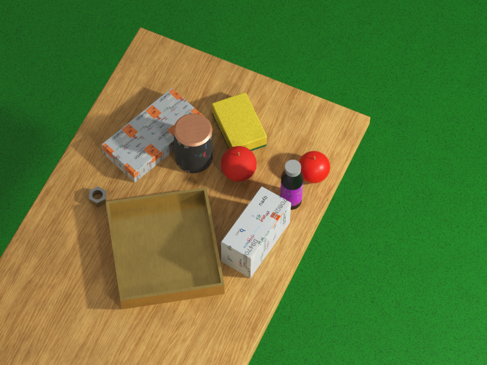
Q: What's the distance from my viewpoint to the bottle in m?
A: about 3.1 meters
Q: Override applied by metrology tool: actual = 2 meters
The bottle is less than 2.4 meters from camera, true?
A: yes
